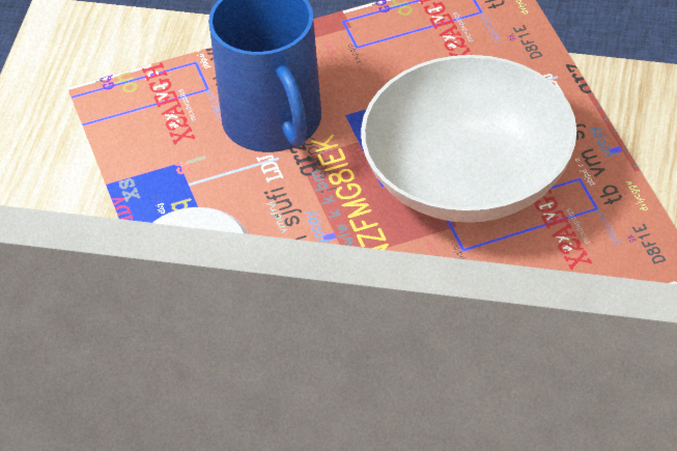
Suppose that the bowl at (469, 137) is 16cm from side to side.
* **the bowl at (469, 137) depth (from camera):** 177cm
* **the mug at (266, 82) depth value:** 171cm
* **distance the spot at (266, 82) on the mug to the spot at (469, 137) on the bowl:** 17cm
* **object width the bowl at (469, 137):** 16cm
